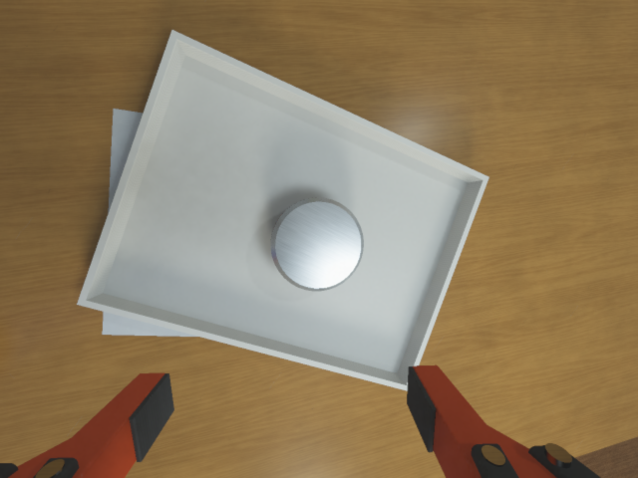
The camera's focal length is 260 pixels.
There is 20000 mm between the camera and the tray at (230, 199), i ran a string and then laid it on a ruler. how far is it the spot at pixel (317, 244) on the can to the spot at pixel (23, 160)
Approx. 260 mm
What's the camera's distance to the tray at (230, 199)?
20000 mm can't be right. It looks like about 246 mm.
